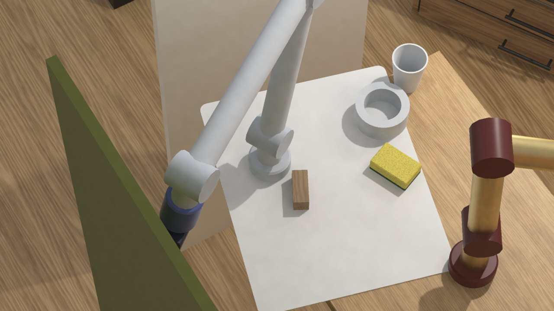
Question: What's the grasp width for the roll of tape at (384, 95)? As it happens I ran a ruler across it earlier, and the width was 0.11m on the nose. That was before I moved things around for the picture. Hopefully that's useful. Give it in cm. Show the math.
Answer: Physical size ~ 11.0 cm (your figure)
No estimate is needed, so the answer is 11.0 cm.
